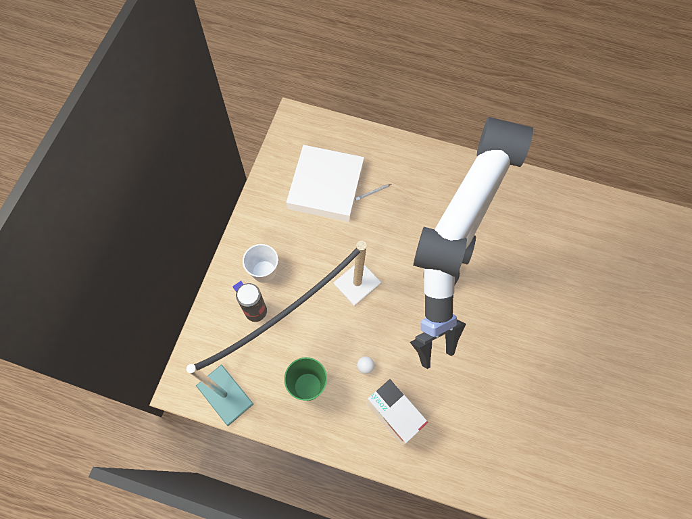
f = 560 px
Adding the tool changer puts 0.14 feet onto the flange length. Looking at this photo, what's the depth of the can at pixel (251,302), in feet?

3.9

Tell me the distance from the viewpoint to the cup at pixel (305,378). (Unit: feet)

4.2

